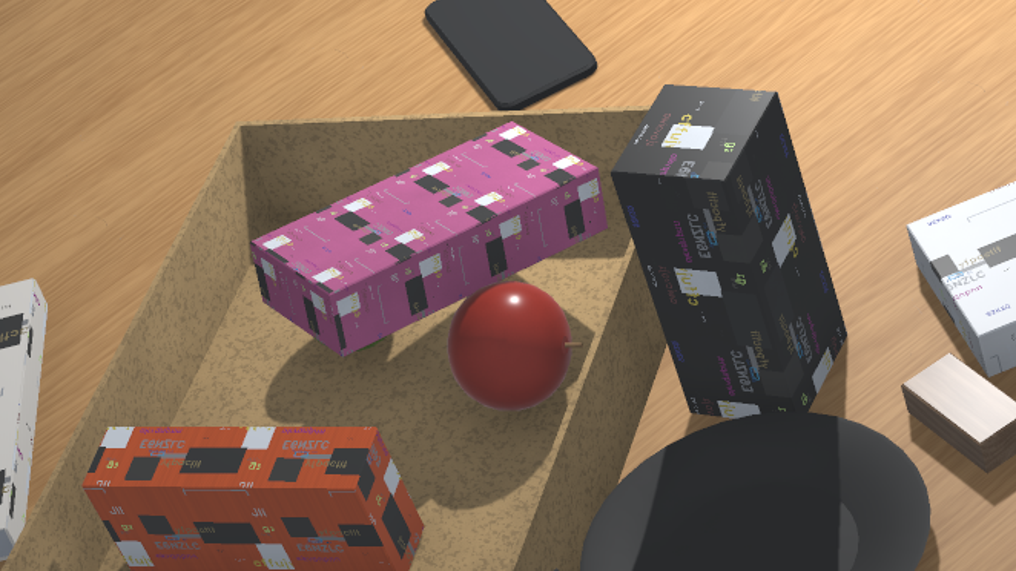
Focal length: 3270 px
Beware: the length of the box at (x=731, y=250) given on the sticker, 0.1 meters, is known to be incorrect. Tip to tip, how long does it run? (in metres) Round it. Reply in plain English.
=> The span of the box at (x=731, y=250) along its longest direction is 0.2 meters.
